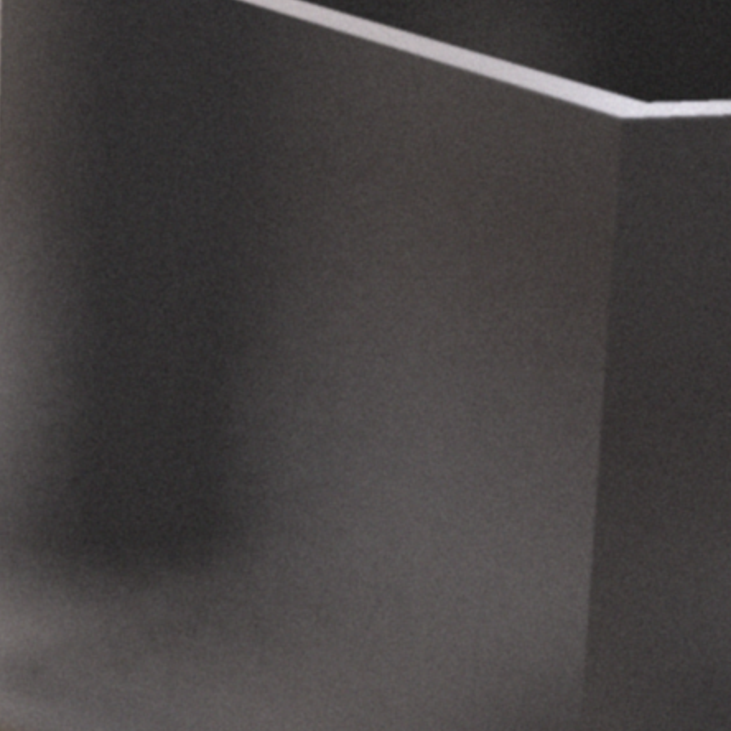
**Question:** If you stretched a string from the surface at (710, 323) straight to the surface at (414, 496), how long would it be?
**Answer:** 8.2 cm

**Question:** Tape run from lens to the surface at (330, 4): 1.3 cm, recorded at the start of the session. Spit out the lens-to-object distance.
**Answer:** It looks closer to 78.2 cm, so I'd double-check that 1.3 cm.

